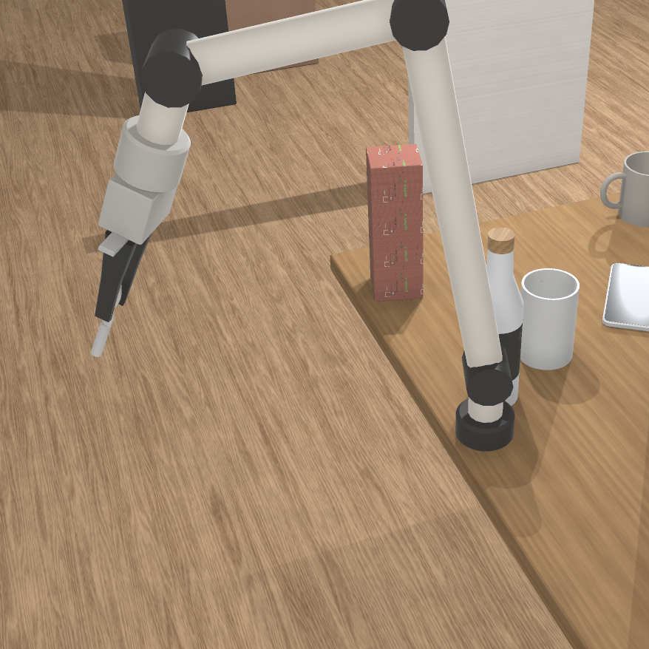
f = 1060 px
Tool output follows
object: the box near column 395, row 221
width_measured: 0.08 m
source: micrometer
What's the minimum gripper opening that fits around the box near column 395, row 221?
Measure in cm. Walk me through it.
True span ≈ 8.0 cm (as stated)
No estimate is needed, so the answer is 8.0 cm.
